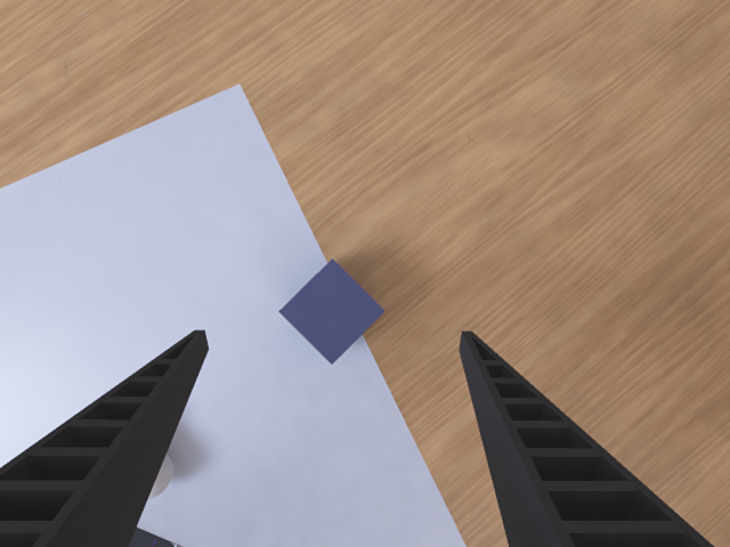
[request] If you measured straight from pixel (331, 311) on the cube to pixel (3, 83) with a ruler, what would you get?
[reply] approx. 27.5 cm
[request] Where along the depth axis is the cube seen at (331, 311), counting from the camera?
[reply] approx. 25.3 cm
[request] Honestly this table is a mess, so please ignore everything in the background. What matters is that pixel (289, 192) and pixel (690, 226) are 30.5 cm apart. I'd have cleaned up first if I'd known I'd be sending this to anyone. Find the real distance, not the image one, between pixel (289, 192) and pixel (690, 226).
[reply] 30.5 cm
